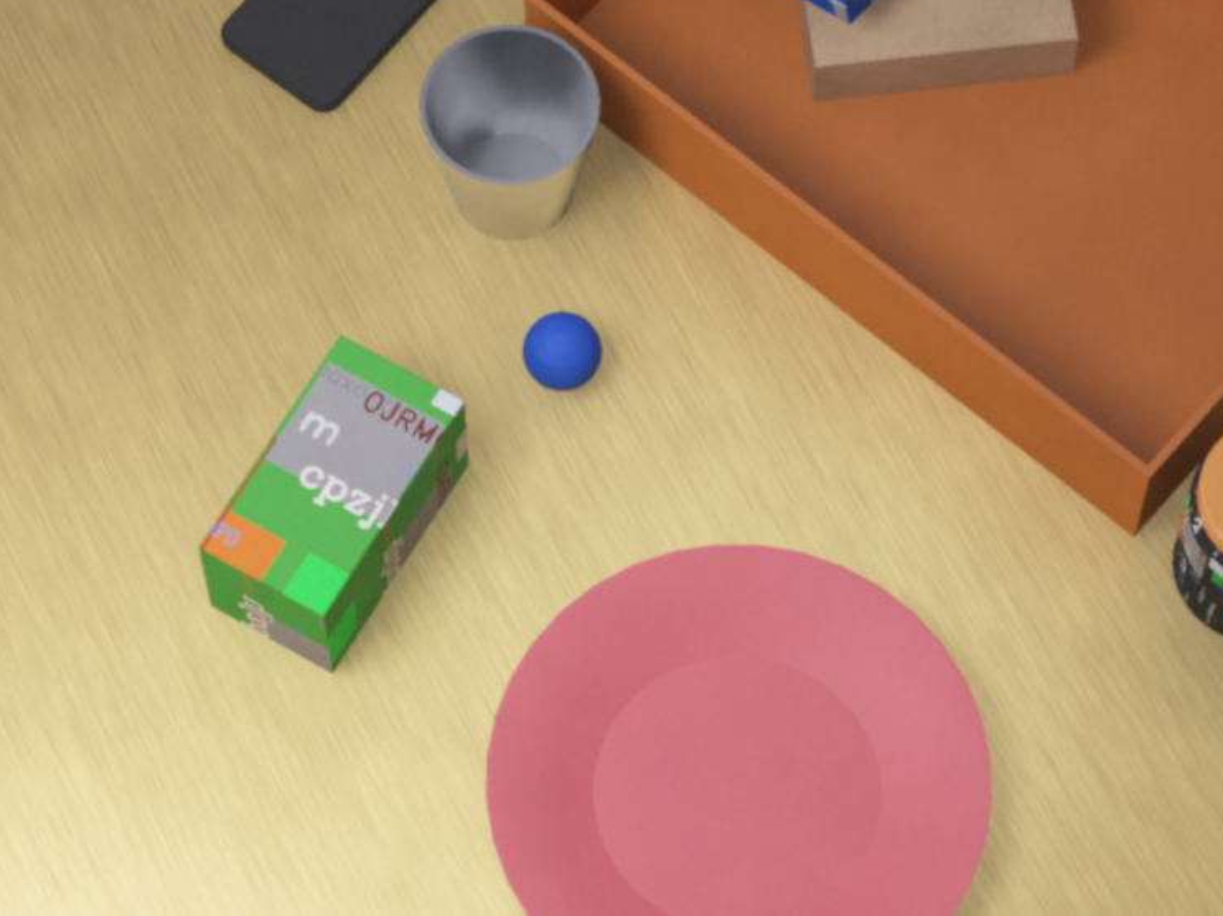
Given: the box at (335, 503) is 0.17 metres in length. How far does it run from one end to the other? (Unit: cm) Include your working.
True size ≈ 17.0 cm (from the question)
No estimate is needed, so the answer is 17.0 cm.
